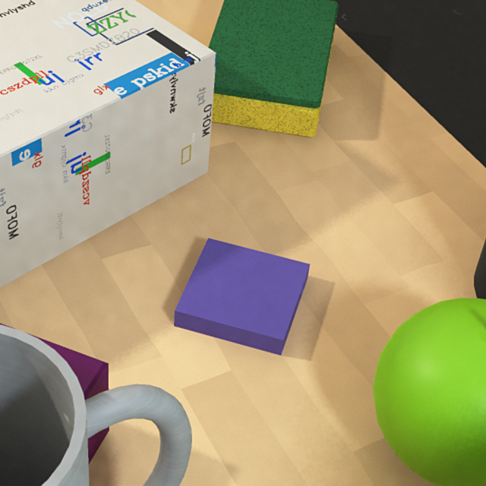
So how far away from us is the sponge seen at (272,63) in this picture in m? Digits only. 0.544
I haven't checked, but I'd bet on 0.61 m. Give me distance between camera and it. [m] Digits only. 0.544
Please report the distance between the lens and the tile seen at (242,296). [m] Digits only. 0.445
